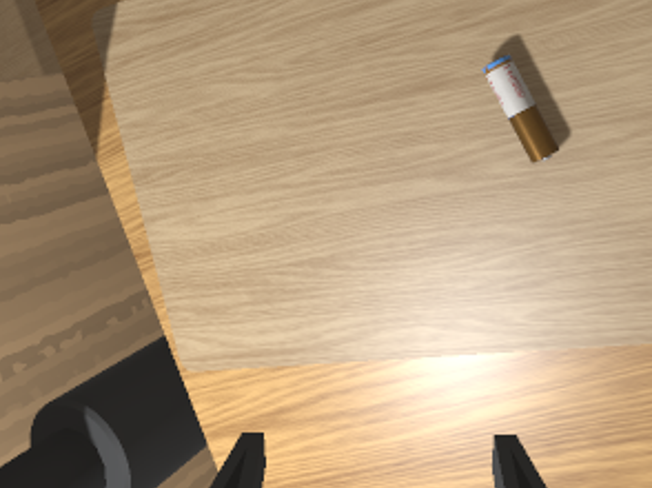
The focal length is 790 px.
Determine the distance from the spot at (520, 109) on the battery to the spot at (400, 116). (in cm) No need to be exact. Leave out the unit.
7
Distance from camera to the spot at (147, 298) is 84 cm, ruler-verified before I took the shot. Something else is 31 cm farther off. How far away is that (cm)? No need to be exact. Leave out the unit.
115
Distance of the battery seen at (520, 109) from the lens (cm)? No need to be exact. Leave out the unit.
35
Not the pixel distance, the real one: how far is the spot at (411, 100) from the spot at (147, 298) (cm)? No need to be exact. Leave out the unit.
52
